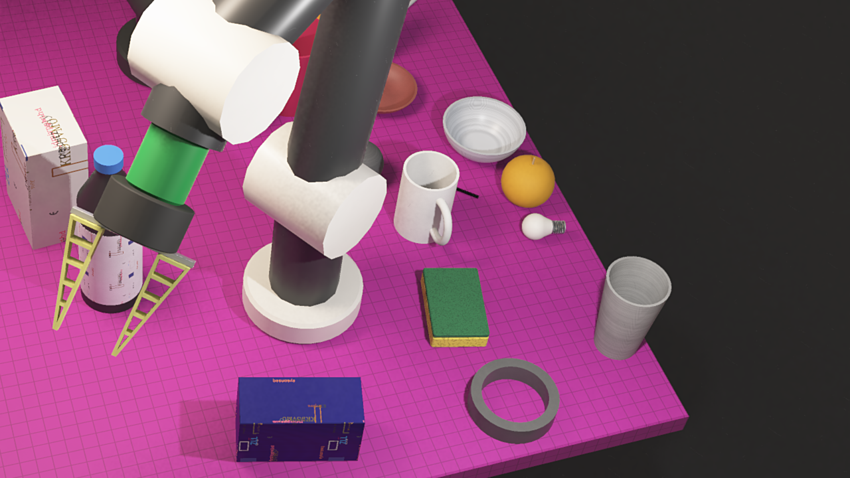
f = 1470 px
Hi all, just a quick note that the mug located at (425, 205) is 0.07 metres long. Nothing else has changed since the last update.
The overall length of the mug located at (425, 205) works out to 0.07 metres.
